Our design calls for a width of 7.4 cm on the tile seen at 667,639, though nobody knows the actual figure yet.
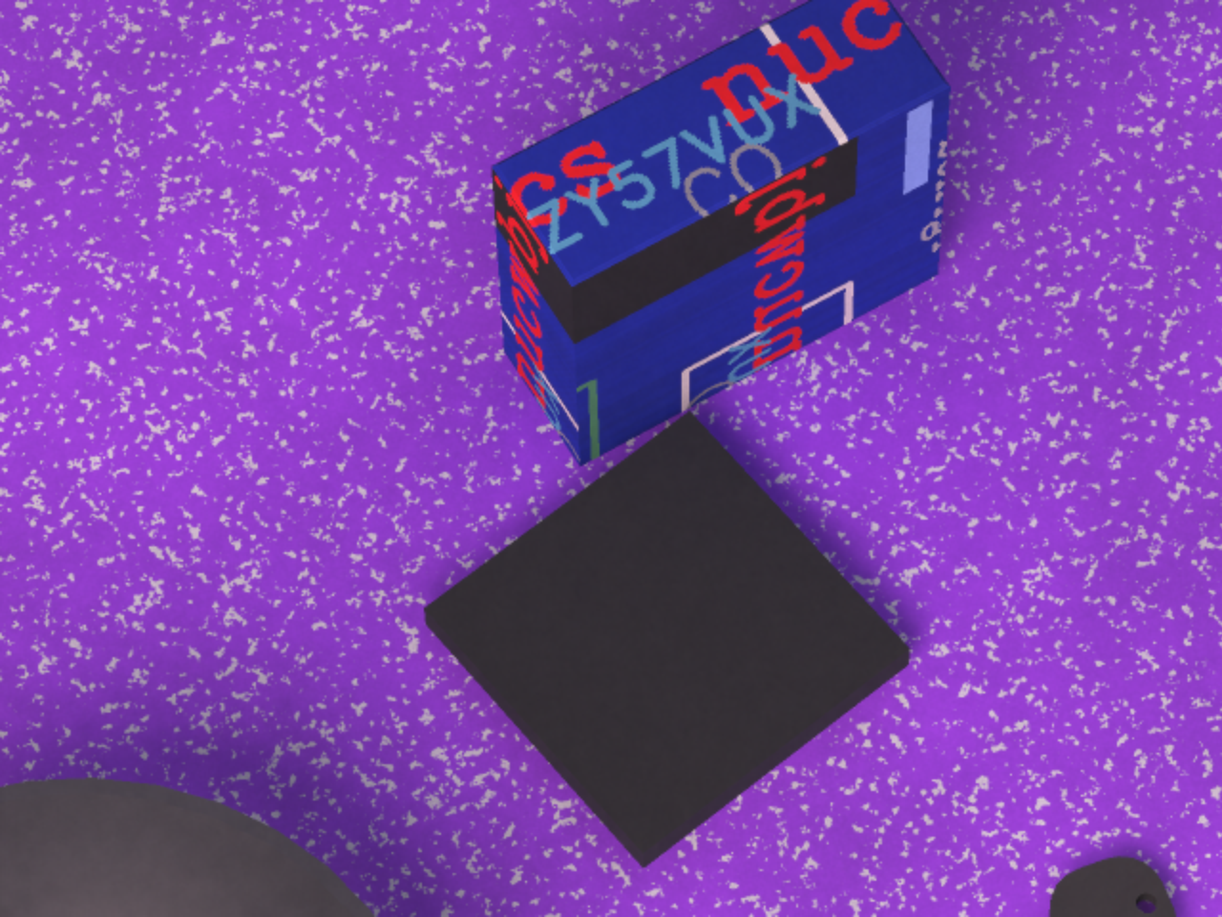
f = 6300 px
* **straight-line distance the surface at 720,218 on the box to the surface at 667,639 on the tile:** 8.4 cm
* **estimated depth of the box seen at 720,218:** 114.2 cm
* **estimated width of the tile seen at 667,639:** 6.6 cm
